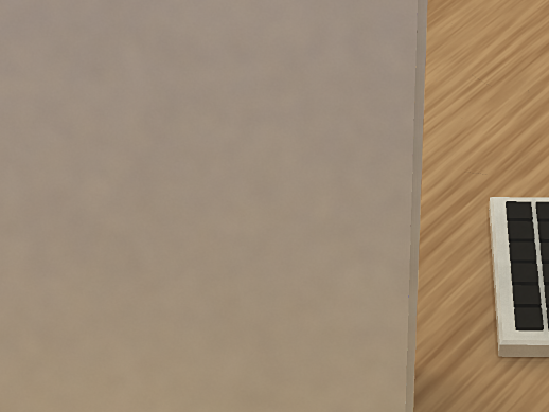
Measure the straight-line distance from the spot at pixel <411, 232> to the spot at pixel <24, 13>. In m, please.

about 0.169 m

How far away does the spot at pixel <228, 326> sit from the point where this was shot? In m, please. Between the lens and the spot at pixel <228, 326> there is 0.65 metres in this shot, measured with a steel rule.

0.65 m

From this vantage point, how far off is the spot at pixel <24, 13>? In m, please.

about 0.555 m

